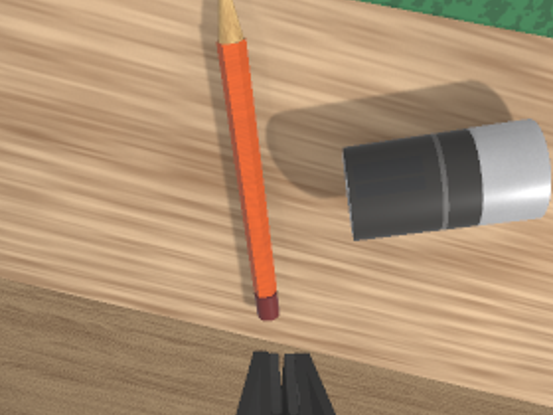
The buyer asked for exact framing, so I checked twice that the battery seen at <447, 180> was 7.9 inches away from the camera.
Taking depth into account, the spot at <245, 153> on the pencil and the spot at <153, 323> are 53.5 inches apart.
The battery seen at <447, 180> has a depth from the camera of 7.9 inches.
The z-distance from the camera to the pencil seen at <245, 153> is 8.7 inches.
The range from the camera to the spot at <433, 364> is 11.4 inches.
